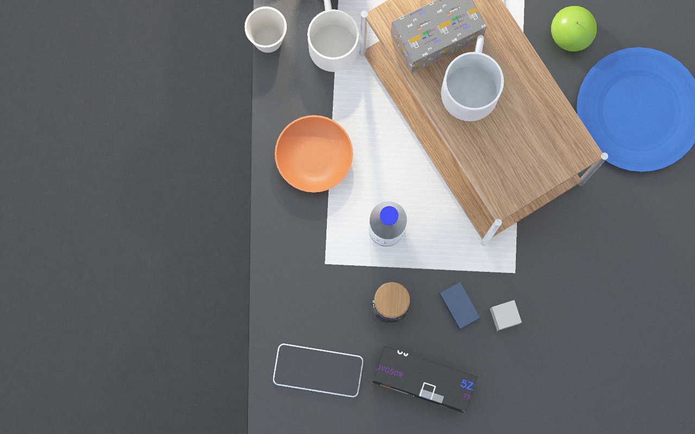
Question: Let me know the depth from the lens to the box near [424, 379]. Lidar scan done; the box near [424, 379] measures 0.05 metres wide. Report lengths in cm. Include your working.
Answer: True span ≈ 5.0 cm (as stated)
Opposite edges: (418, 398), (431, 361)
Apparent span = √((431 − 418)² + (398 − 361)²) = 39 px
Focal length ≈ 1560 px
Depth = focal length × true span / apparent span = 1560 × 5.0 / 39 = 200.0 cm
